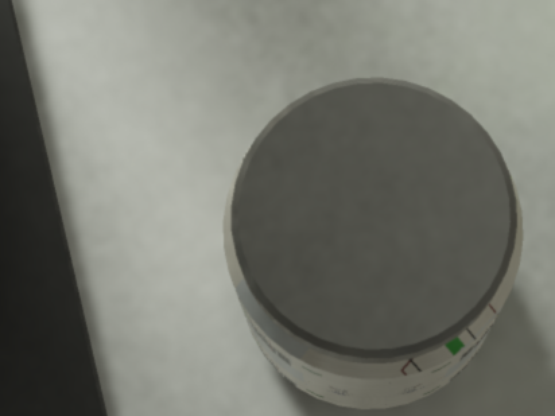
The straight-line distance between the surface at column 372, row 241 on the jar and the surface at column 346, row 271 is 1 centimeter.
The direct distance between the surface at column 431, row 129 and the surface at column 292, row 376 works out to 10 centimeters.
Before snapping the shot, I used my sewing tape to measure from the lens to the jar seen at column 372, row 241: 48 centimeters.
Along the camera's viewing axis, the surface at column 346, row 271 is 48 centimeters out.
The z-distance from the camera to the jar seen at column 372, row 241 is 48 centimeters.
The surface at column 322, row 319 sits 48 centimeters from the camera.
